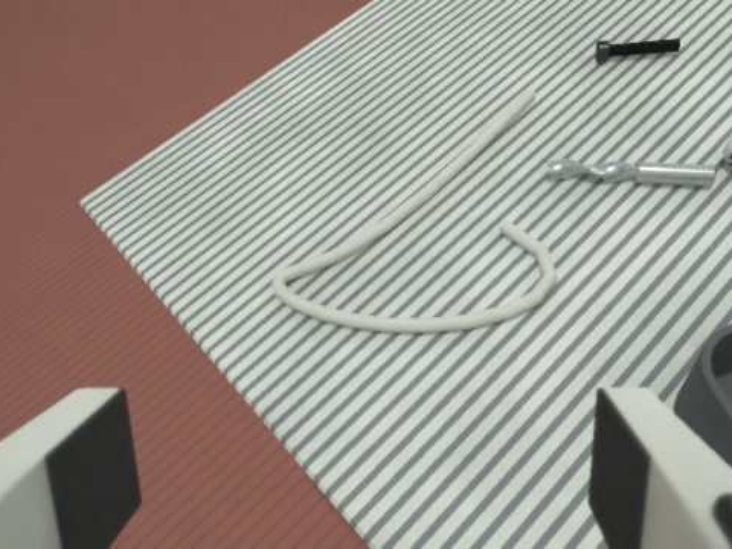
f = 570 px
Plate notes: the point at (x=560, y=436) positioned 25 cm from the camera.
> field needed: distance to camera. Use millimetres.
250 mm.
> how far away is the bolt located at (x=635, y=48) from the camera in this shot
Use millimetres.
Roughly 368 mm.
